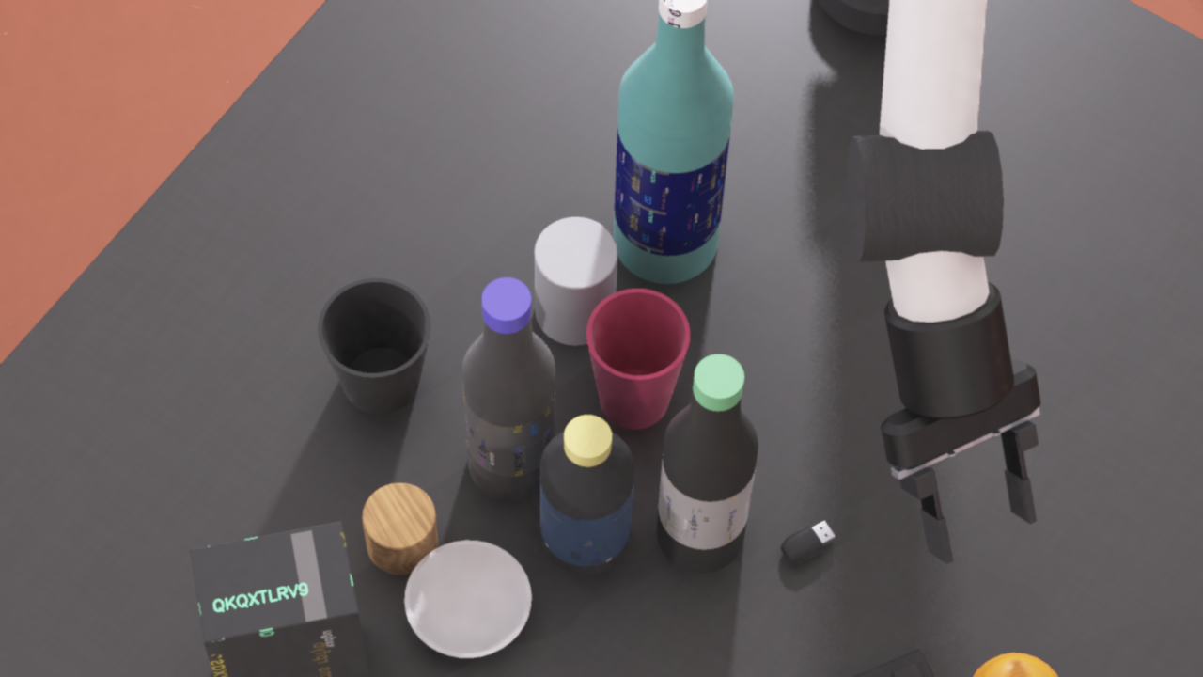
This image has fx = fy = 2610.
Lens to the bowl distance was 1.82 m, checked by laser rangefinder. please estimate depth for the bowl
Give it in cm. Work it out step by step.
Depth = 182.0 cm (as stated)
So the depth is 182.0 cm.
